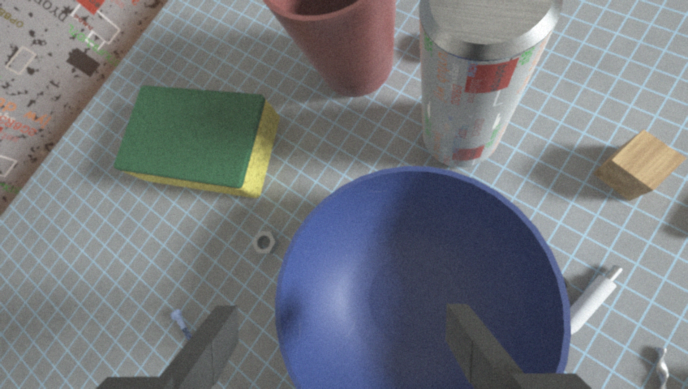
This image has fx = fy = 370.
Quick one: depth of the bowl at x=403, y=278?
24.6 cm
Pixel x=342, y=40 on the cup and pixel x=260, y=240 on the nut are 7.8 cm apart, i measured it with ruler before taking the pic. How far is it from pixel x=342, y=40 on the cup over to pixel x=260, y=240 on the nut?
7.8 cm
